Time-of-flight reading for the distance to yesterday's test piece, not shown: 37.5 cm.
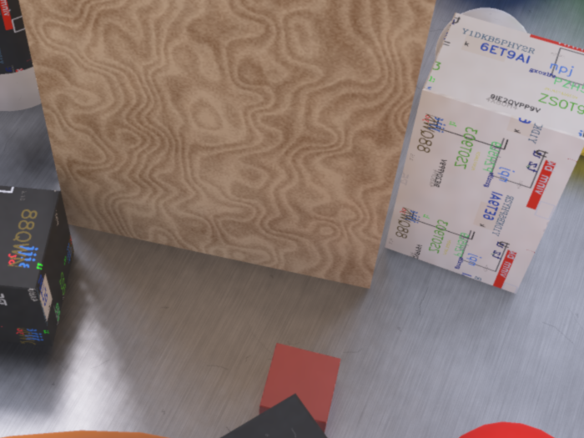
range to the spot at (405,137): 73 cm
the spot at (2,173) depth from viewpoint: 69.2 cm
